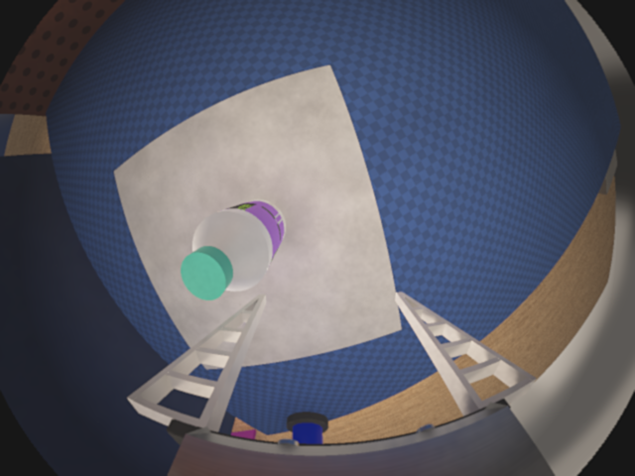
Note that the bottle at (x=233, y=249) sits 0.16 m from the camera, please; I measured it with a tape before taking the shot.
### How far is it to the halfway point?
0.08 m

